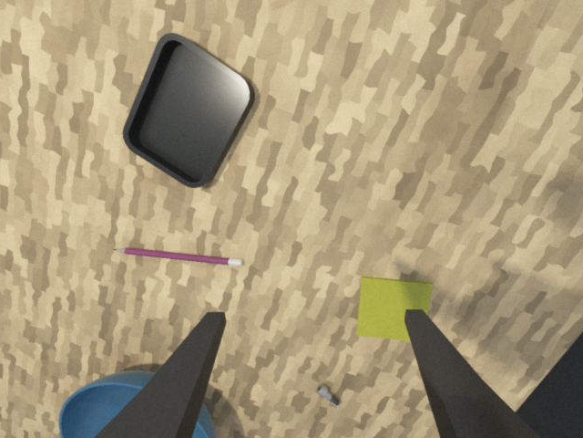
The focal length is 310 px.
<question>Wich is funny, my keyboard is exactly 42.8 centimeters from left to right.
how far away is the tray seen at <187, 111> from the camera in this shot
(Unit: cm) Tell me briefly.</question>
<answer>Depth: 29.5 centimeters.</answer>
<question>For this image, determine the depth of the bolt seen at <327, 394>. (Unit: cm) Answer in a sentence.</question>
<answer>The depth is 36.2 centimeters.</answer>
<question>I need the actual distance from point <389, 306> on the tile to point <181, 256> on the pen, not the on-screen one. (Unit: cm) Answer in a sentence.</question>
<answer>It's about 22.3 centimeters.</answer>
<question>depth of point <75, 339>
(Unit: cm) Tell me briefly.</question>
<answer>41.9 centimeters.</answer>
